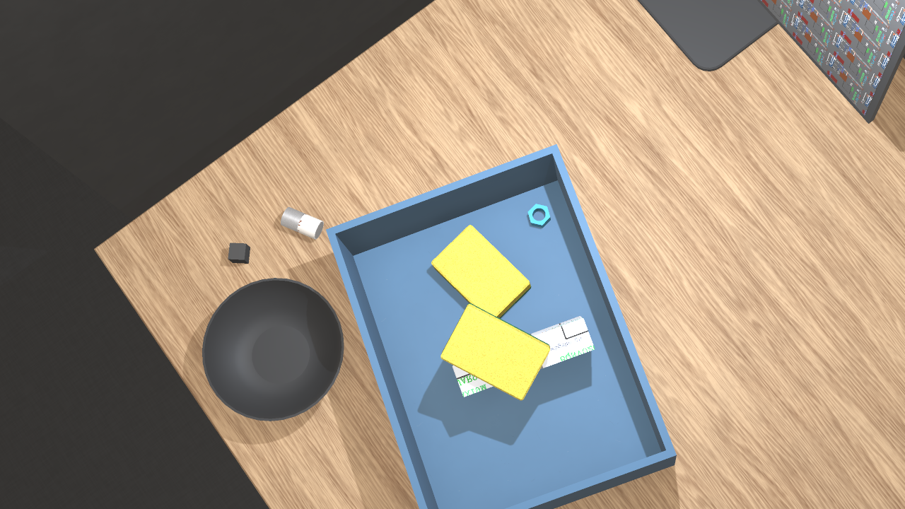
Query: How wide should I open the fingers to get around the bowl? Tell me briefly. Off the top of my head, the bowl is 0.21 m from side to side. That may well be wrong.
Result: Looks like 0.18 m.
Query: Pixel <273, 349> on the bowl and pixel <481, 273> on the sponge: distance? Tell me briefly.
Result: The distance is about 0.29 m.
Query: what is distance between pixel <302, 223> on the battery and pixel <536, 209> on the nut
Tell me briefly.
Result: approx 0.3 m
